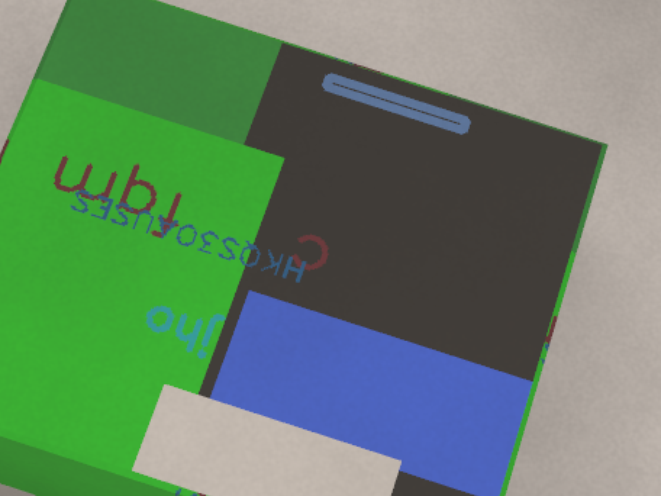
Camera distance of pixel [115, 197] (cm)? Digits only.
32
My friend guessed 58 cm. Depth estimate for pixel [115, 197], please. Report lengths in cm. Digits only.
32
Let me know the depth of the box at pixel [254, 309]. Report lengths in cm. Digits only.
31.5
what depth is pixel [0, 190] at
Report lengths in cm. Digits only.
31.9
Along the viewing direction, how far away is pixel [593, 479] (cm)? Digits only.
33.9
